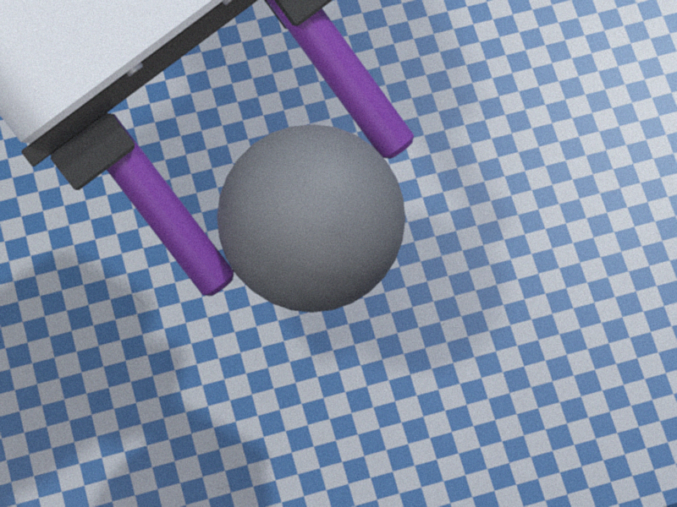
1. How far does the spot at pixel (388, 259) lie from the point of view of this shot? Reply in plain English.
48.1 centimetres or so.
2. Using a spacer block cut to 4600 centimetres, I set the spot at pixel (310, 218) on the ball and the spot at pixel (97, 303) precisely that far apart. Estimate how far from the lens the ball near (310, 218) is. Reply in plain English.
Approximately 46.4 centimetres.
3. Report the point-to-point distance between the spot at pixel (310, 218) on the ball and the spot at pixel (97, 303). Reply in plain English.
4600 centimetres can't be right. It looks like about 16.5 centimetres.
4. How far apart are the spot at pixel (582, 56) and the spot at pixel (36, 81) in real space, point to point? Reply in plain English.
Around 26.8 centimetres.
